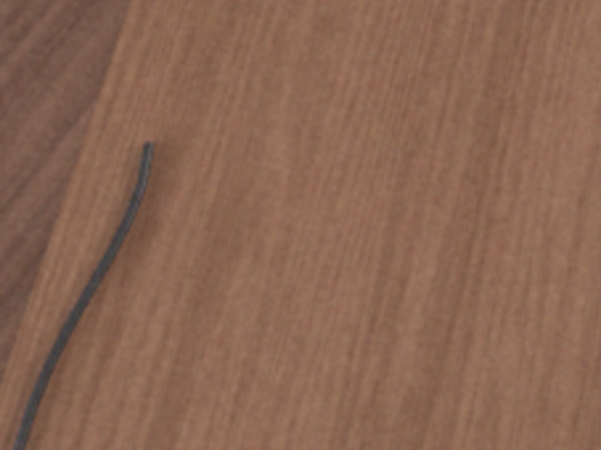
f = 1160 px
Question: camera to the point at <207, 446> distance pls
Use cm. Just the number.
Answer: 37.7

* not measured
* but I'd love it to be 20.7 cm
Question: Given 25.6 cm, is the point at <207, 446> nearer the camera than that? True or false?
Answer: false

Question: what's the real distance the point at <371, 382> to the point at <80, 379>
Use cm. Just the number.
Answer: 9.6

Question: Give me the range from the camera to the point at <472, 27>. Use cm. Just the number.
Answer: 41.9

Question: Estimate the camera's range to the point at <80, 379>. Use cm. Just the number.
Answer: 38.3

